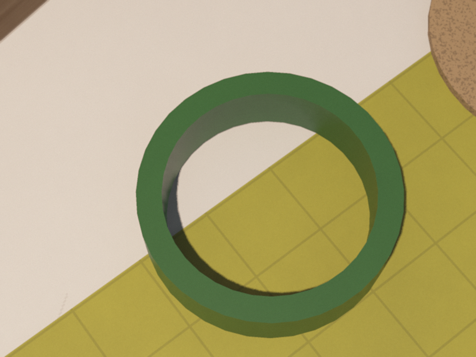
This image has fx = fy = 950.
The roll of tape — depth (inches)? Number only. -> 14
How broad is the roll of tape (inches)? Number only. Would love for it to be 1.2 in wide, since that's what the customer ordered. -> 3.7
